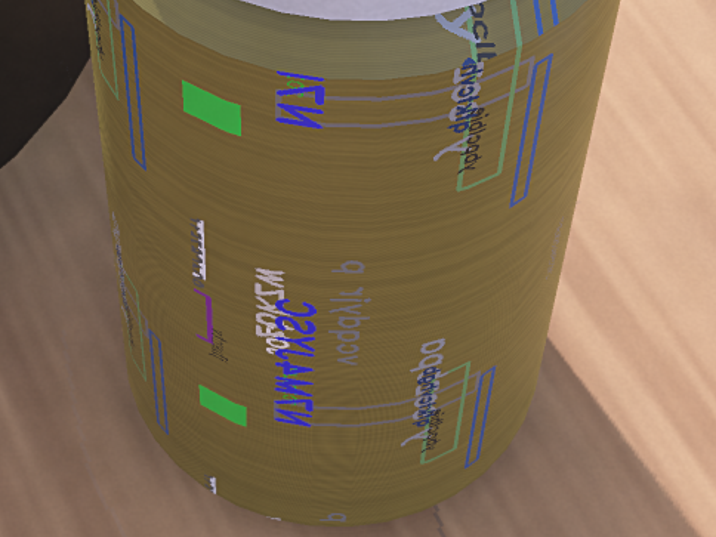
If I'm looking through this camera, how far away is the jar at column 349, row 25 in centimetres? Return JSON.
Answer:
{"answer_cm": 22.3}
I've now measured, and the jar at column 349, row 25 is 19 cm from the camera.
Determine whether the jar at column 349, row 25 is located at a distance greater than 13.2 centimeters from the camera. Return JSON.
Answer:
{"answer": true}
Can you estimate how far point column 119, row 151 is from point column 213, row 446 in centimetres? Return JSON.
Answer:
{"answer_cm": 5.3}
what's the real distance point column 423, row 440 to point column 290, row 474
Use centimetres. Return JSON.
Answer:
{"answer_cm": 1.9}
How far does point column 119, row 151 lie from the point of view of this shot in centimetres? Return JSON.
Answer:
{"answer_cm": 22.5}
